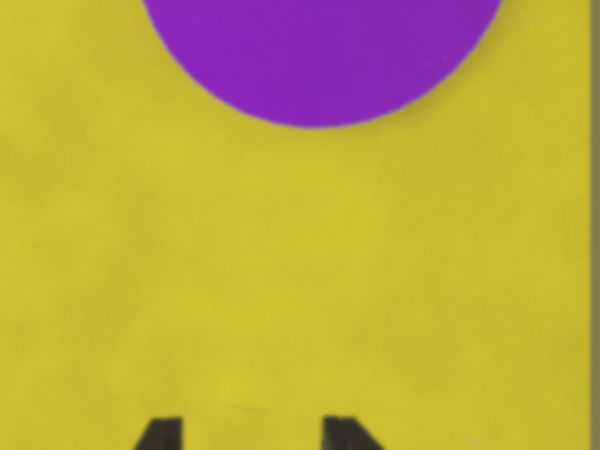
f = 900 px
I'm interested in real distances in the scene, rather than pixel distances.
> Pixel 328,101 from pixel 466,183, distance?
It's about 45 mm.
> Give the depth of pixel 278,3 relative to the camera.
Pixel 278,3 sits about 223 mm away.
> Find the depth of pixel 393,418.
It's roughly 267 mm from the lens.
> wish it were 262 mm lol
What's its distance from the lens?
Somewhere near 267 mm.
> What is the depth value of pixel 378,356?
About 260 mm.
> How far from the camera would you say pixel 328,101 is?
232 mm or so.
